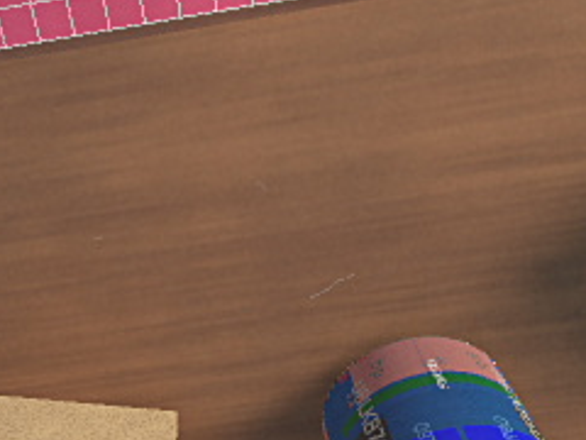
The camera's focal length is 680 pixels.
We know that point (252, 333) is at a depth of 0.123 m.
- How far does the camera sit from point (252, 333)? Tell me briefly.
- Depth: 0.123 m.
